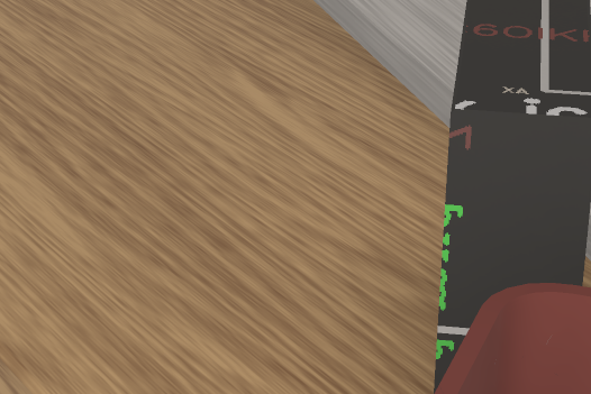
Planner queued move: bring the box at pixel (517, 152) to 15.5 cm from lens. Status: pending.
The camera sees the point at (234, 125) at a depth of 53.2 cm.
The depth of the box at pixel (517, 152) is 34.1 cm.
